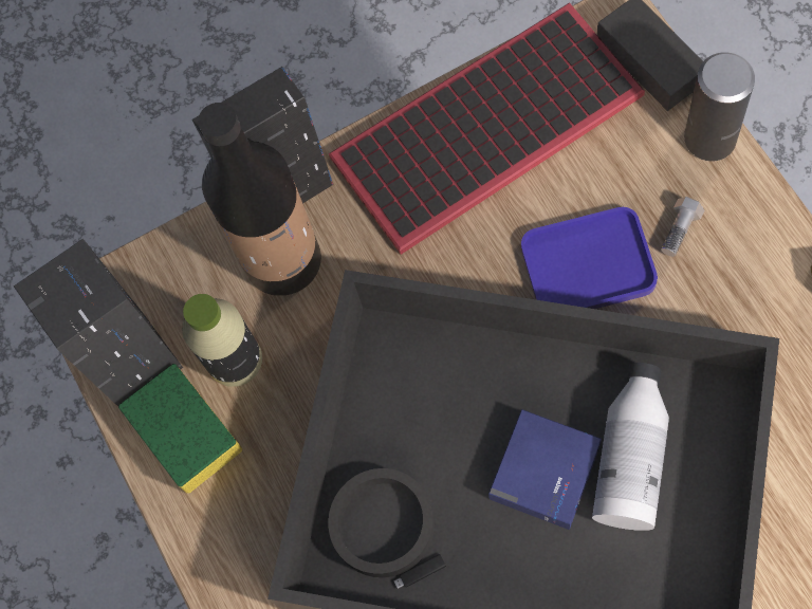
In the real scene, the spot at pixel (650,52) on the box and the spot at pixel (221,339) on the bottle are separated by 0.5 metres, point to point.
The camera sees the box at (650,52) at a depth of 1.4 metres.
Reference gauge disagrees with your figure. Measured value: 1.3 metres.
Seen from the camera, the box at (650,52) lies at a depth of 1.3 metres.
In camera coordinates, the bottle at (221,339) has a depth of 1.1 metres.
